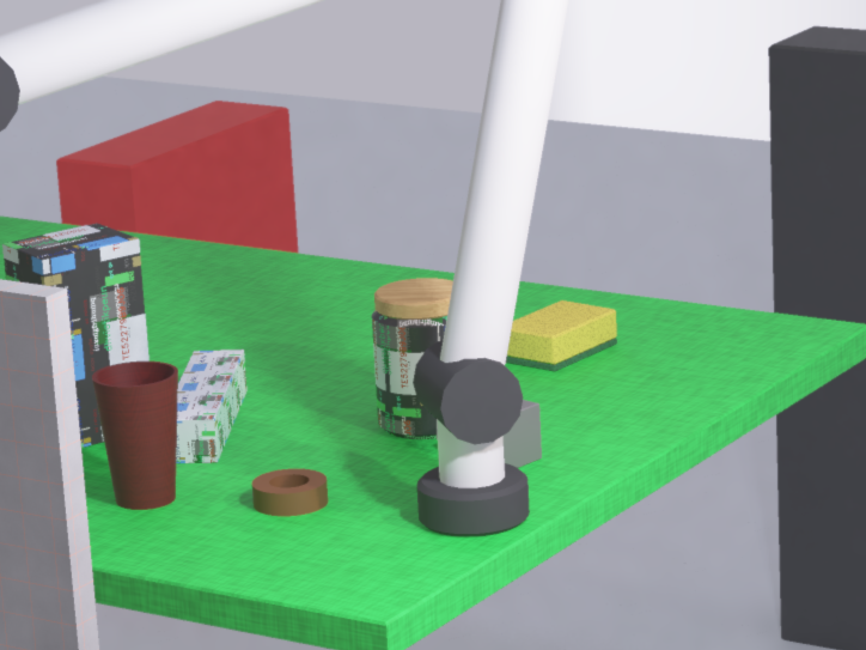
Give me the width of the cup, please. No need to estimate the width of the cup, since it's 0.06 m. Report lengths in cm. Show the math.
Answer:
Real size = 6.0 cm (as stated)
So the width is 6.0 cm.
